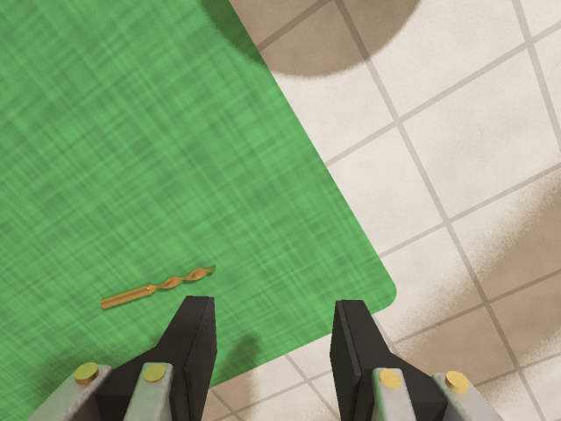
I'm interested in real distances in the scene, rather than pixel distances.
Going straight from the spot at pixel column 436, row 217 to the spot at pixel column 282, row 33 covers 11 cm.
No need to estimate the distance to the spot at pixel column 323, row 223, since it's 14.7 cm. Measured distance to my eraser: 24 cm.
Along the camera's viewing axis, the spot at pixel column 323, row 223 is 14.7 cm out.
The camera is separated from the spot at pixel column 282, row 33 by 11.9 cm.
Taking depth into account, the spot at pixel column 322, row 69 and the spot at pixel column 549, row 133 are 9.8 cm apart.
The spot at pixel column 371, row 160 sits 13.6 cm from the camera.
